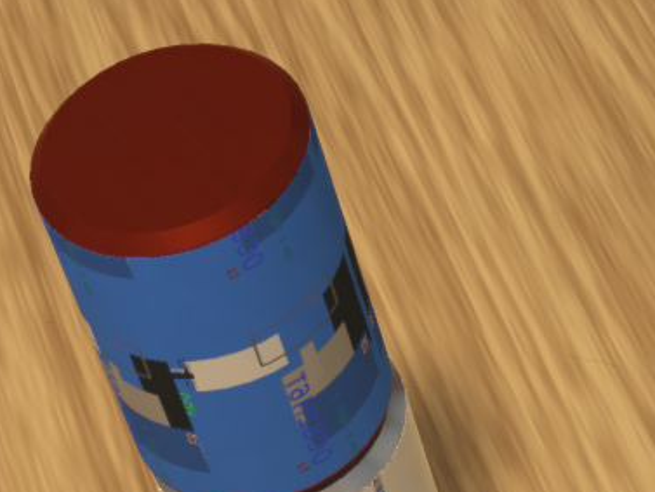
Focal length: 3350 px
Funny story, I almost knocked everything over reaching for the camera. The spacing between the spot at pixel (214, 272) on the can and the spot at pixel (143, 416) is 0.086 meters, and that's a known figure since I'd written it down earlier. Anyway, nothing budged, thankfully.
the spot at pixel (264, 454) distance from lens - 1.103 meters
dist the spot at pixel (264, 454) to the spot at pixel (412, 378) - 0.236 meters
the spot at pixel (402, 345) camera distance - 1.345 meters
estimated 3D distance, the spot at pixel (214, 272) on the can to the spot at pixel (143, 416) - 0.086 meters
